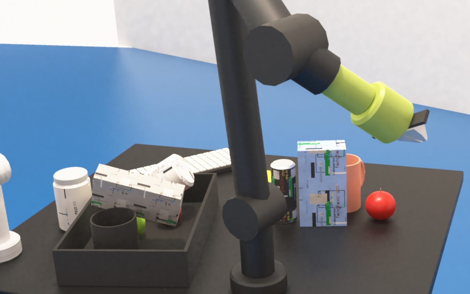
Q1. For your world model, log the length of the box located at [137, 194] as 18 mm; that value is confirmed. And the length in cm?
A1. About 18 cm, going by the photo. Is 18 mm a typo?

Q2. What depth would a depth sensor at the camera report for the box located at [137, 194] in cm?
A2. 151 cm

